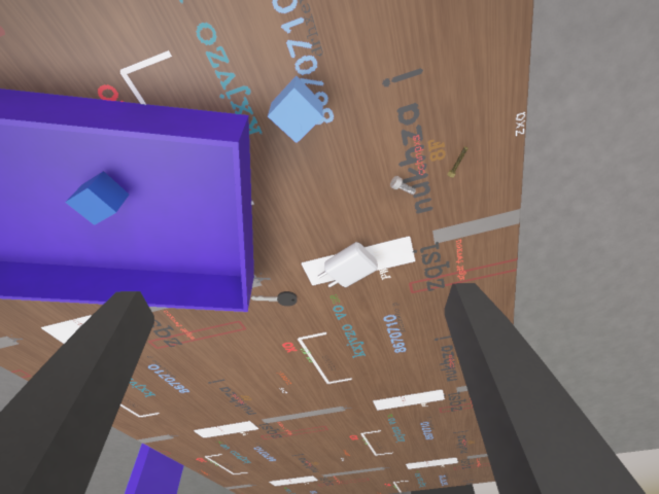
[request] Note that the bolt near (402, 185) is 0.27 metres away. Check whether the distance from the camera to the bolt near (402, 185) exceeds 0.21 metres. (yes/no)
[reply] yes
